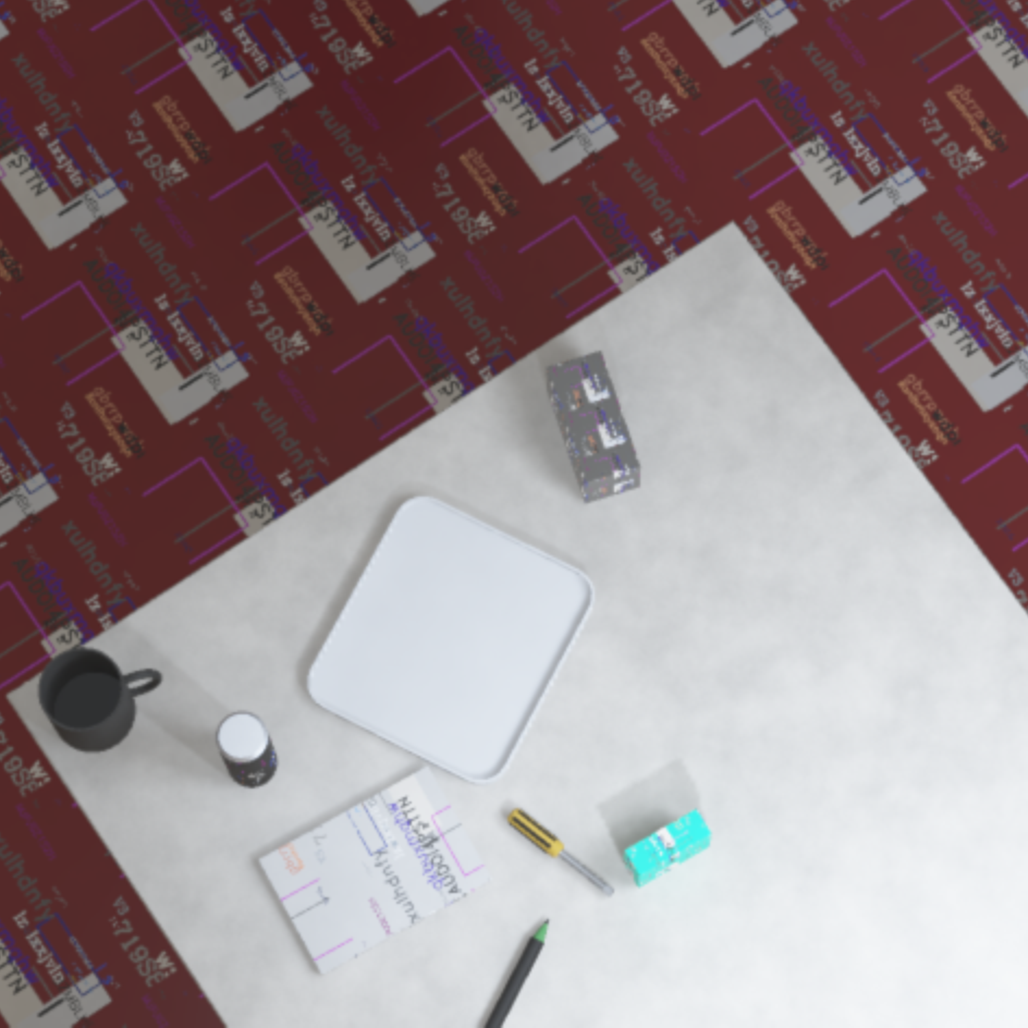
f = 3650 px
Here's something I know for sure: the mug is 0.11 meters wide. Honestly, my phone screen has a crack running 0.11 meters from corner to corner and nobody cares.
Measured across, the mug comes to 0.11 meters.
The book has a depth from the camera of 3.94 meters.
